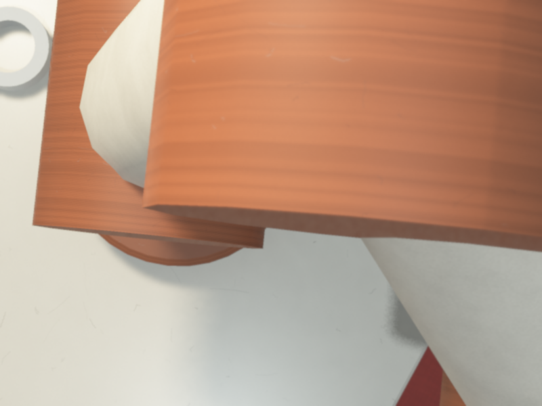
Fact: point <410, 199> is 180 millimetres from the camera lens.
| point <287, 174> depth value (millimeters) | 184 |
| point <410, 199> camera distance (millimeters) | 180 |
